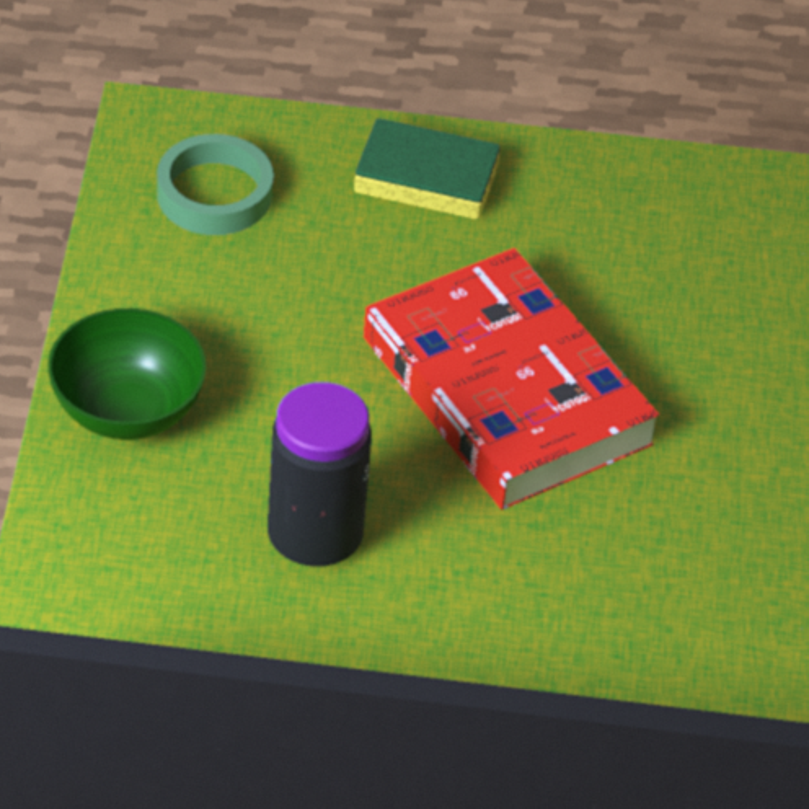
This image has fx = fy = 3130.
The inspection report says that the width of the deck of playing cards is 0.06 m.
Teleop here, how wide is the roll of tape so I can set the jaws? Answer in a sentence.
It's about 0.09 m across.
